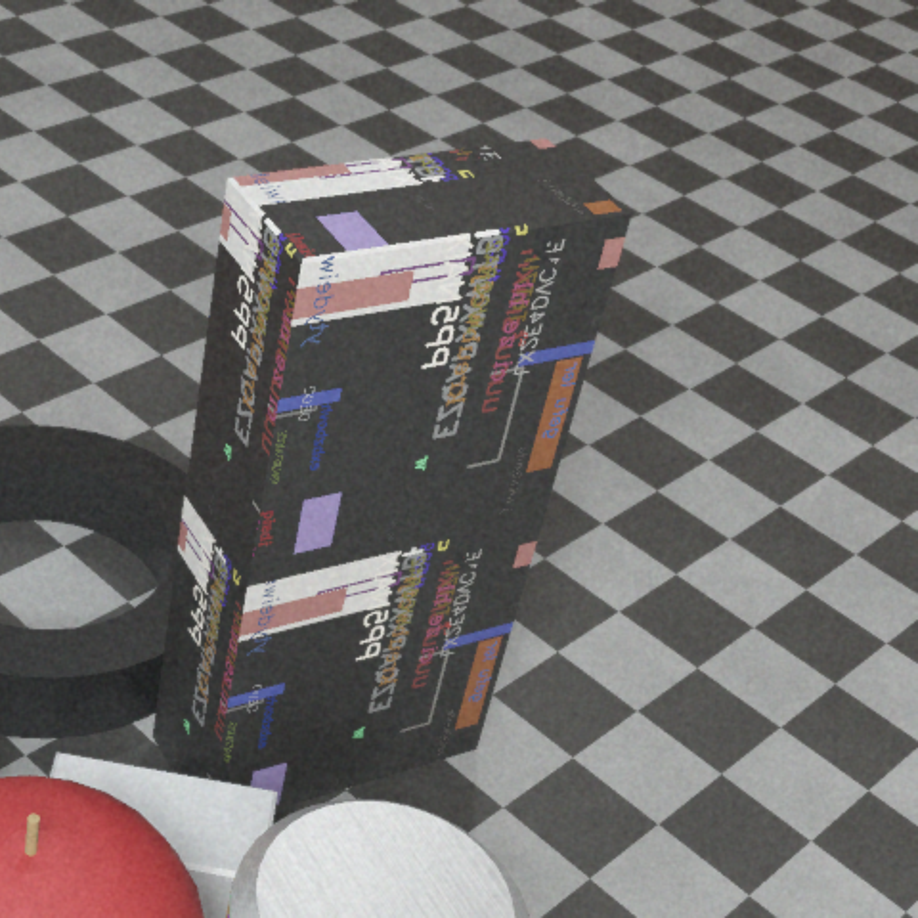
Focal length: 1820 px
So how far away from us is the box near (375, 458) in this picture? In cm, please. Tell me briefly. The box near (375, 458) sits about 43.3 centimetres away.
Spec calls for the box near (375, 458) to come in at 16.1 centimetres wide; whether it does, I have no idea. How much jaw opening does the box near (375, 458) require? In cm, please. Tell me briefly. Looks like 9.4 centimetres.
